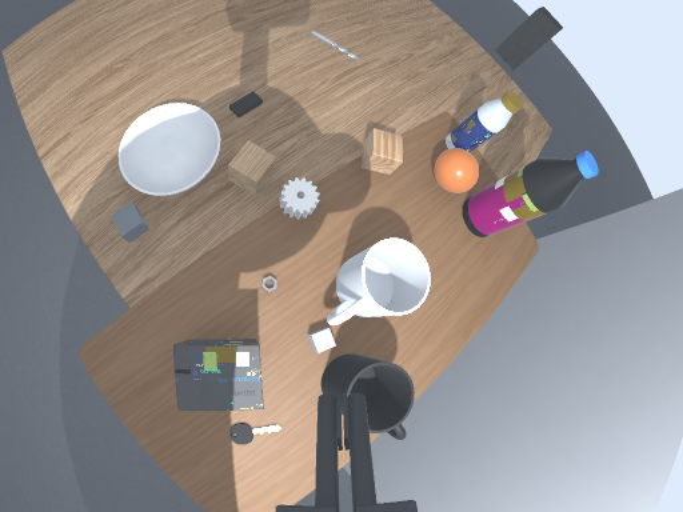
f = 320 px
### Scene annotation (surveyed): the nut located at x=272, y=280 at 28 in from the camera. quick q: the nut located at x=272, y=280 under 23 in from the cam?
no

